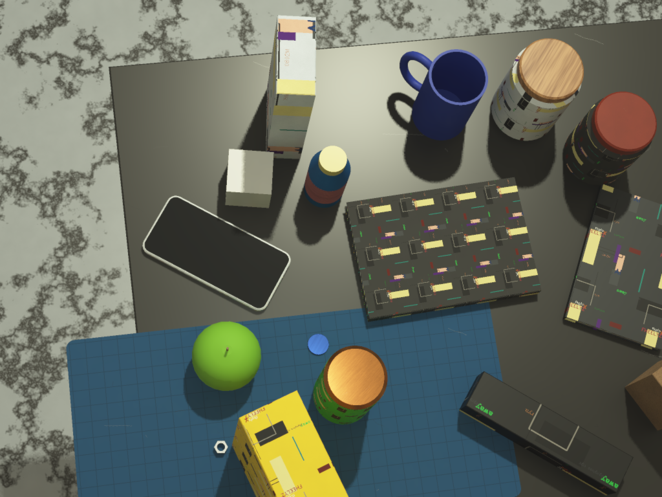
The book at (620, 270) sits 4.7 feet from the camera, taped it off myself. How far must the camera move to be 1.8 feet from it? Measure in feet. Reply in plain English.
That comes to 2.9 feet.
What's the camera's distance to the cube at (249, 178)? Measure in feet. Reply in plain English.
4.5 feet from the camera.
